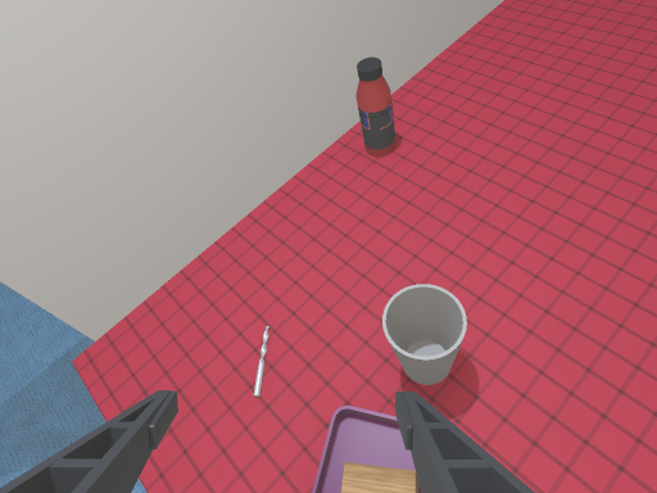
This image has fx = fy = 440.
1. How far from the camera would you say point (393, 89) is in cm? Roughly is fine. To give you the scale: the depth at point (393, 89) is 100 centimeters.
100
